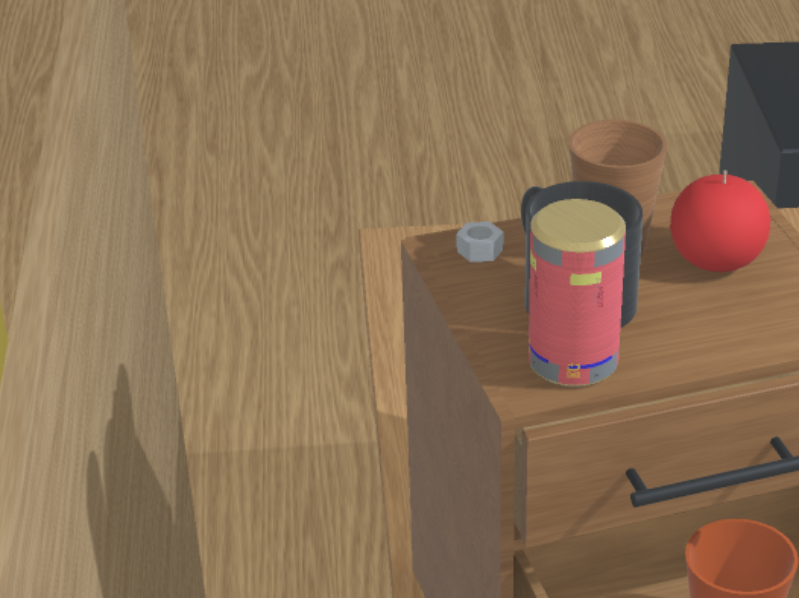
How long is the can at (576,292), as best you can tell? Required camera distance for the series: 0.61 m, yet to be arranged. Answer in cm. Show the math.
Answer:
Distance from the camera: about 127.2 cm
Opposite edges: (574, 386), (578, 199)
Size in pixels = sqrt((578 - 574)^2 + (386 - 199)^2) = 187 px
Focal length: about 1800 px
Actual size = distance from the camera * size in pixels / focal length = 127.2 * 187 / 1800 = 13.2 cm
